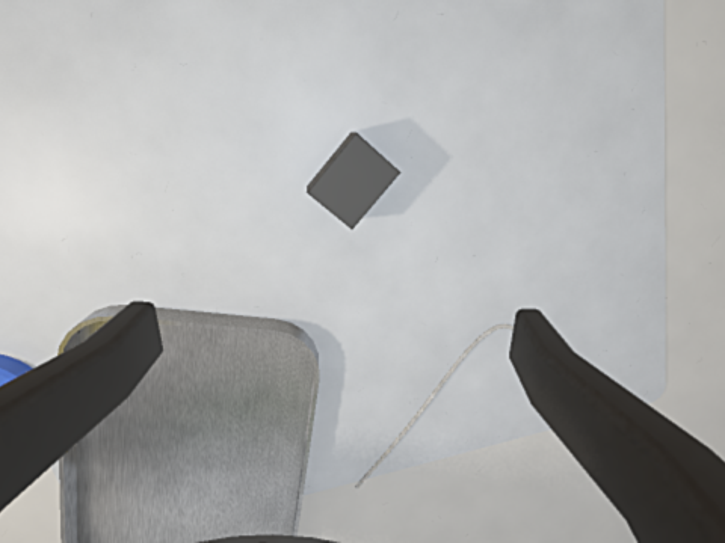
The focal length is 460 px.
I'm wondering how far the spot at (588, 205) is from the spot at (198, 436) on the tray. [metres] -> Just about 0.391 metres.
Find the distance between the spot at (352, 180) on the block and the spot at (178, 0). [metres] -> roughly 0.167 metres
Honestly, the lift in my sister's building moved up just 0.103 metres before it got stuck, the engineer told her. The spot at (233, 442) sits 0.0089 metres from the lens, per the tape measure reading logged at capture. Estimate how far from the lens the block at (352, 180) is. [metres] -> 0.321 metres, roughly.
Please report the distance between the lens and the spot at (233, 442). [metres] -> Roughly 0.415 metres. The 0.0089 metres figure must have the wrong number or unit.
